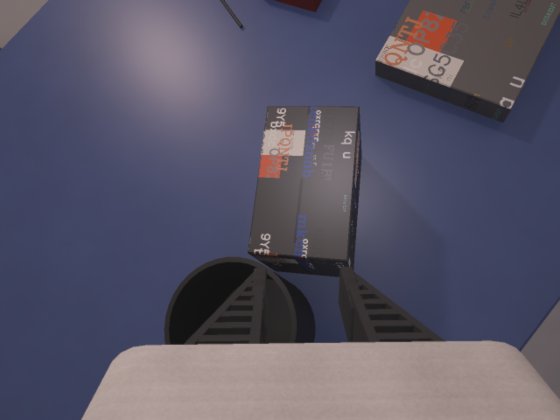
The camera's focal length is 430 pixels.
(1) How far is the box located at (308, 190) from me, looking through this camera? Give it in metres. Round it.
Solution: 0.27 m
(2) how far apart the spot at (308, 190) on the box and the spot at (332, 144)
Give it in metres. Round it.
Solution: 0.03 m
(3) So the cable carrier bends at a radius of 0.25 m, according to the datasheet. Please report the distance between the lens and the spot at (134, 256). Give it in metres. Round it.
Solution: 0.37 m
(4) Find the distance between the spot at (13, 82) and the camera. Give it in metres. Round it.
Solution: 0.45 m
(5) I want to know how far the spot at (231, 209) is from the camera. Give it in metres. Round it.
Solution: 0.36 m
